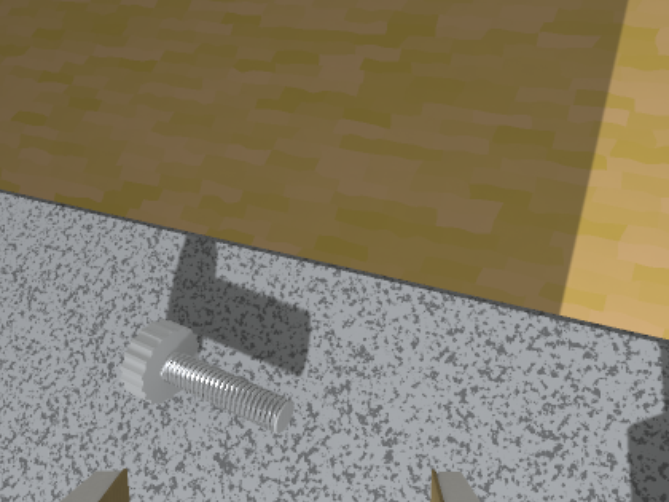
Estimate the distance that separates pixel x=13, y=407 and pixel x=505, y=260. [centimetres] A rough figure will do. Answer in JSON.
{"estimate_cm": 69}
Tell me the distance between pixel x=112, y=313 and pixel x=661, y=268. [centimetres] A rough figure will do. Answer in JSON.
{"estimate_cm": 74}
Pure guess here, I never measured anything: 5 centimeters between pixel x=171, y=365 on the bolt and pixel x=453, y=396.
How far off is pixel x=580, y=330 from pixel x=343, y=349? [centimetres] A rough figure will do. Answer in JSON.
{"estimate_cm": 7}
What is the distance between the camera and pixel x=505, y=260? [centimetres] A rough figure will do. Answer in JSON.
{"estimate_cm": 77}
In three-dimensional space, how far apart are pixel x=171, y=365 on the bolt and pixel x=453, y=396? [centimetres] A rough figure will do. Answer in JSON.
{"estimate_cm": 8}
